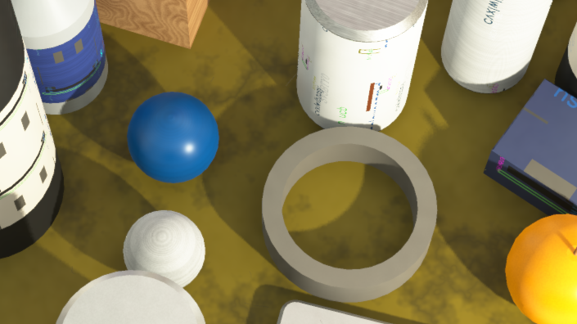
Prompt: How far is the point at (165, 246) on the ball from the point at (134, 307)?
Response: roughly 8.7 cm

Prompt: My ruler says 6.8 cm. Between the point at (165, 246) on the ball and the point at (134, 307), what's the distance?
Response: Based on your figure, 6.8 cm.

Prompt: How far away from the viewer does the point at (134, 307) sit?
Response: The camera is 53.1 cm from the point at (134, 307).

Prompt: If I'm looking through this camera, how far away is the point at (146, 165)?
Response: It's 62 cm away.

